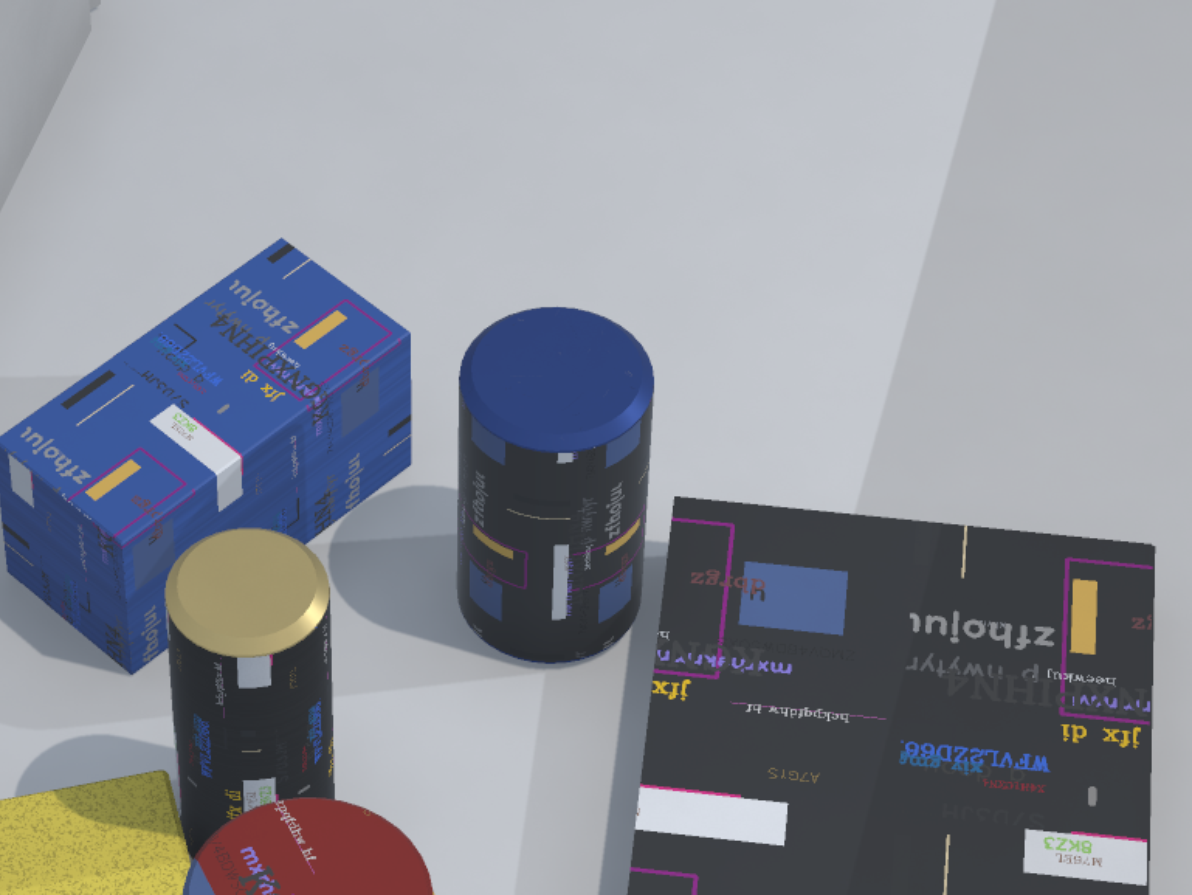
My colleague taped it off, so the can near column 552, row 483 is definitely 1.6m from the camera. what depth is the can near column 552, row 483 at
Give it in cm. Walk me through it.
Distance from the camera ≈ 160.0 cm (from the question)
There's nothing to calculate: the depth is 160.0 cm.
